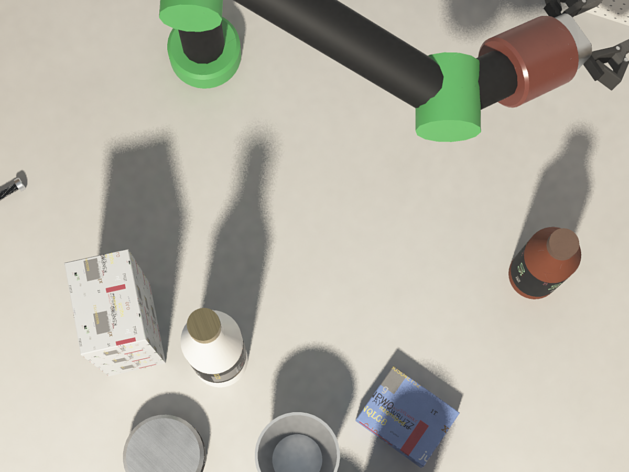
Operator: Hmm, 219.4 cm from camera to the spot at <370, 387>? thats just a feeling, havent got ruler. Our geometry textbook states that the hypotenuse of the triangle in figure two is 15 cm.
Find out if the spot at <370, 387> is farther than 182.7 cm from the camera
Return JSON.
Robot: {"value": false}
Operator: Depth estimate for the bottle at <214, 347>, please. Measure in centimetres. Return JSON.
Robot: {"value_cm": 104.2}
